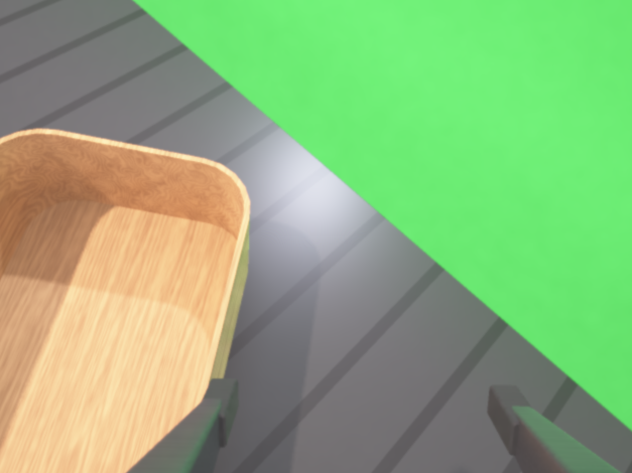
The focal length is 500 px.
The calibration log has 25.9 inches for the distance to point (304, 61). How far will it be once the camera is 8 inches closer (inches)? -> It works out to 17.9 inches.
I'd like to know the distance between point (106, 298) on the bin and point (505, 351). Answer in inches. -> I get 10.9 inches.
